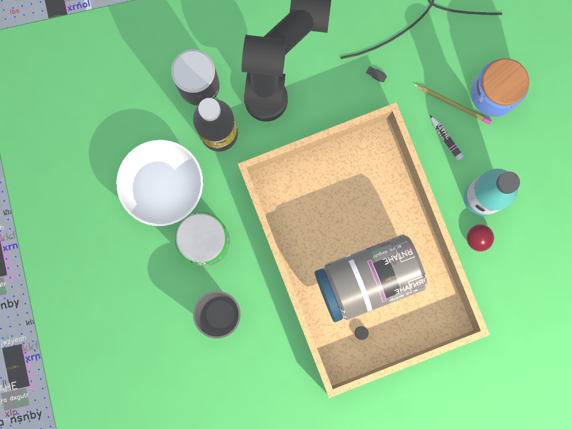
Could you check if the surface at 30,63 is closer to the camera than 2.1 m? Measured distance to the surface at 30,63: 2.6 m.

No

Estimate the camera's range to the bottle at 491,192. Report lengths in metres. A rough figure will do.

It's 2.3 m away.

